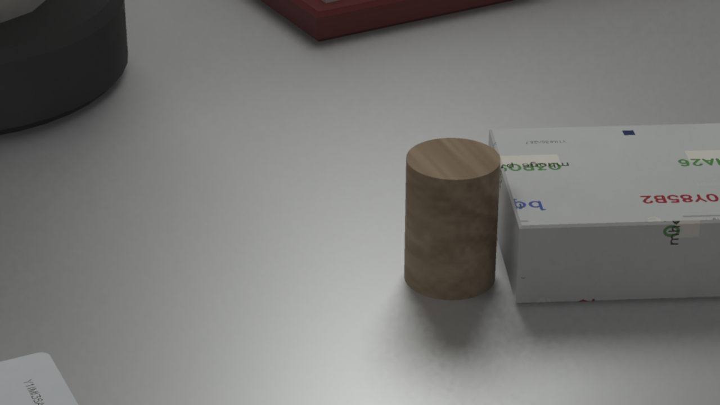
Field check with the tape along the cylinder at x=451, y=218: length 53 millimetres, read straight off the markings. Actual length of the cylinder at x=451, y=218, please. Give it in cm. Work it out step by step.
Actual span ≈ 5.3 cm (your figure)
So the length is 5.3 cm.
